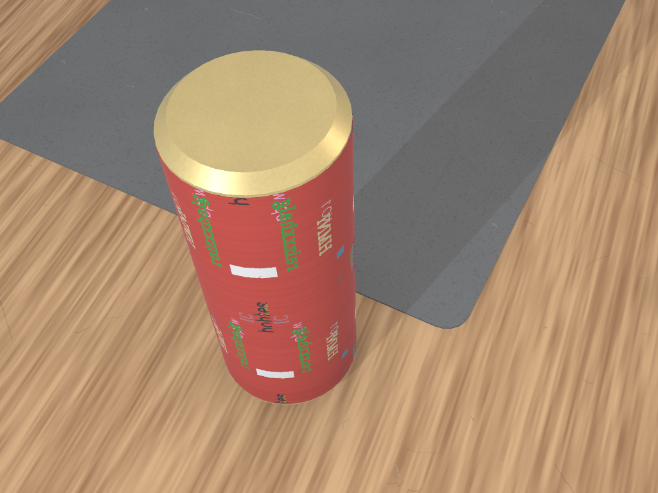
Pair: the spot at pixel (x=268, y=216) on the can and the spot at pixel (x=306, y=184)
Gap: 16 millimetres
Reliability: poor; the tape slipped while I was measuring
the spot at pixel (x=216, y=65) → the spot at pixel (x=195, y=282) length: 139 millimetres
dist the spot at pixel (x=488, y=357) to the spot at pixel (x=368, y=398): 51 millimetres
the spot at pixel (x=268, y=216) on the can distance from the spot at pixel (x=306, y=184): 13 millimetres
